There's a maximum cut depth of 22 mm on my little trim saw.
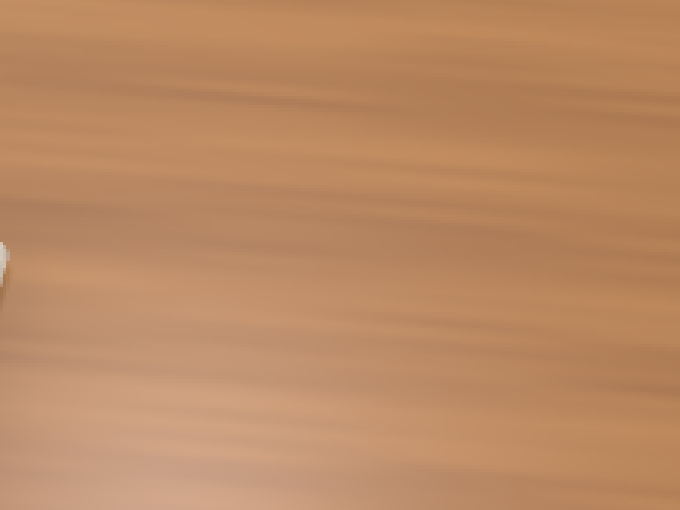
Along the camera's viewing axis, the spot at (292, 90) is 259 mm out.
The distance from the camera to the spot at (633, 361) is 248 mm.
